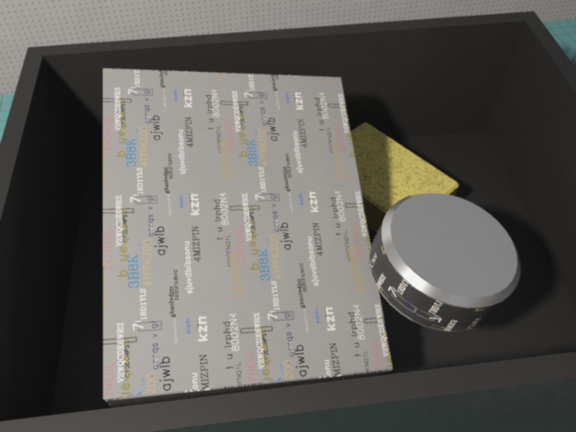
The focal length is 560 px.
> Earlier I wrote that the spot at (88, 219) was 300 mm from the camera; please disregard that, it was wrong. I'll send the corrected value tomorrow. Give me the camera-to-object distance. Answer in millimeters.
466 mm
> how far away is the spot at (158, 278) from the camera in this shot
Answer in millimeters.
317 mm
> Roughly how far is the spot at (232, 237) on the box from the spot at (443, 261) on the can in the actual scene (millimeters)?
124 mm
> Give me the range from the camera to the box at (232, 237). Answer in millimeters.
336 mm
